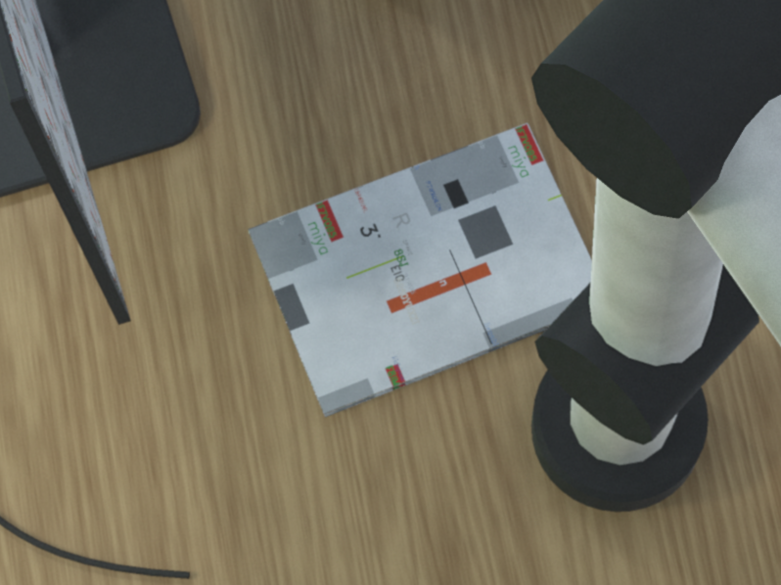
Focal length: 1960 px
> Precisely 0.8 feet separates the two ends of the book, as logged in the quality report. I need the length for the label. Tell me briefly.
0.8 feet, as you mentioned.
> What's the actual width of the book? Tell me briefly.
0.6 feet wide.
